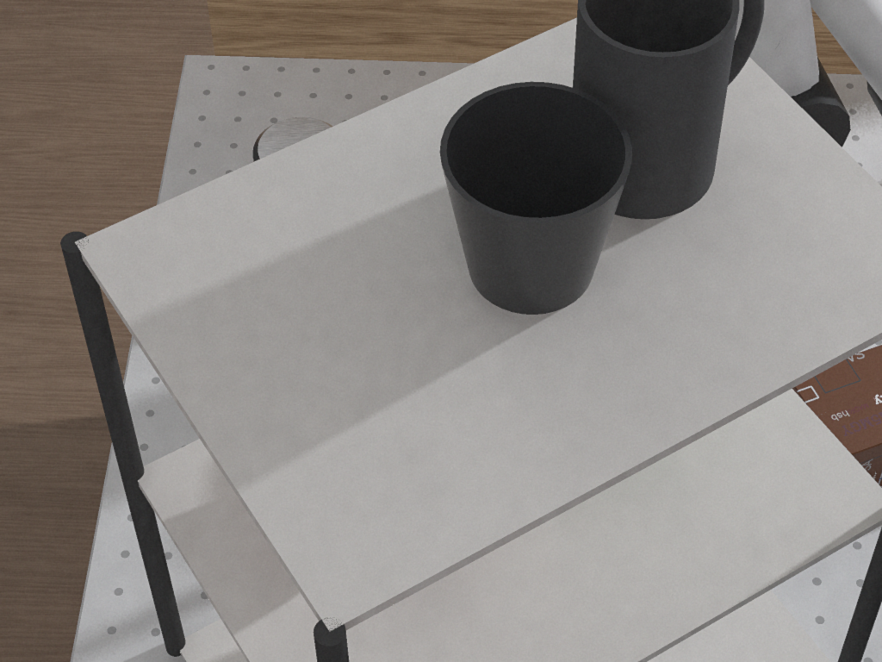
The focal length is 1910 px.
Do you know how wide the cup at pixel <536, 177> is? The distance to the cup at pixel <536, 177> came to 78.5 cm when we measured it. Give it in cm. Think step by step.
Distance = 78.5 cm (given)
Opposite edges: (442, 166), (611, 222)
Size in the image = sqrt((611 - 442)^2 + (222 - 166)^2) = 178 px
Real size = distance * size in the image / focal length = 78.5 * 178 / 1910 = 7.3 cm
